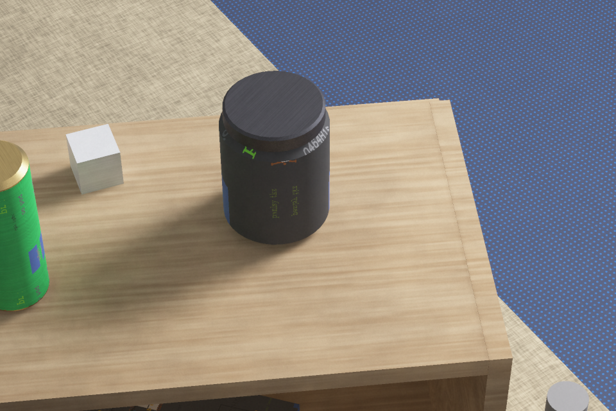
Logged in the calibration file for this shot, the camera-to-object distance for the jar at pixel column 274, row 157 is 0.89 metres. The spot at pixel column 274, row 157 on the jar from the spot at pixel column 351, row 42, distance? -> Around 1.44 metres
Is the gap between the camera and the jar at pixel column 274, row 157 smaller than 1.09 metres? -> Yep
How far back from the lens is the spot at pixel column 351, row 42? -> Around 2.31 metres
